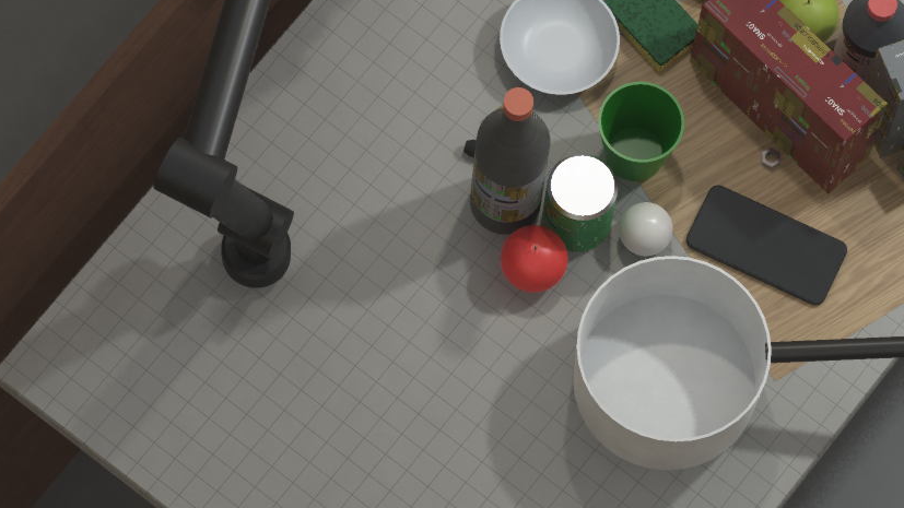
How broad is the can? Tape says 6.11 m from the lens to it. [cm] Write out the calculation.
Depth: about 611.0 cm, as given
Edge pixels: (545, 196), (613, 209)
Apparent span = sqrt((613 - 545)^2 + (209 - 196)^2) = 69 px
Focal length: about 4700 px
Real span = depth * apparent span / focal length = 611.0 * 69 / 4700 = 9.0 cm
